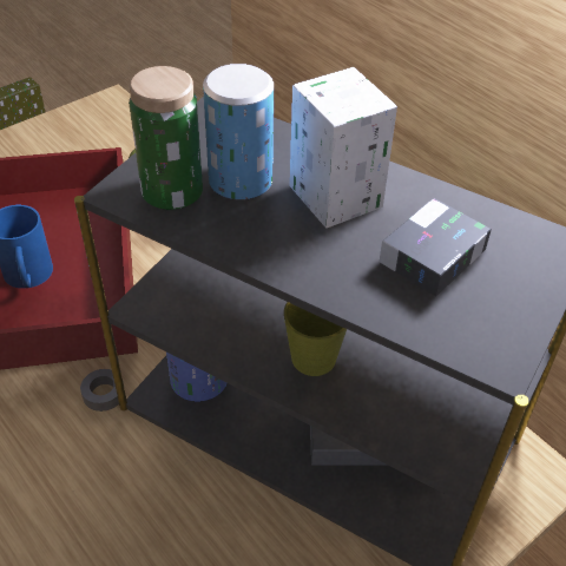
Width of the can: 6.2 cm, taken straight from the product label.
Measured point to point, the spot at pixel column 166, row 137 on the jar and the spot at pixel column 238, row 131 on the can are 6.5 cm apart.
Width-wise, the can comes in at 6.2 cm.
